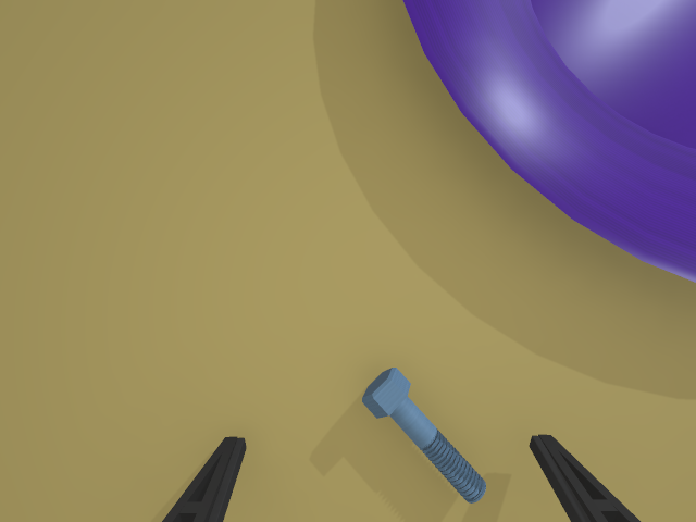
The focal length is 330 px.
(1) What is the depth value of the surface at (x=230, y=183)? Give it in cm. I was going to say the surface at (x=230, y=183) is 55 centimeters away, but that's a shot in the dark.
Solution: 11.4 cm.
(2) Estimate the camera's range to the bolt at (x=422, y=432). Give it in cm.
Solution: 9.3 cm.
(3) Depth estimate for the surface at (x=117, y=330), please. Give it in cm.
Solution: 10.4 cm.
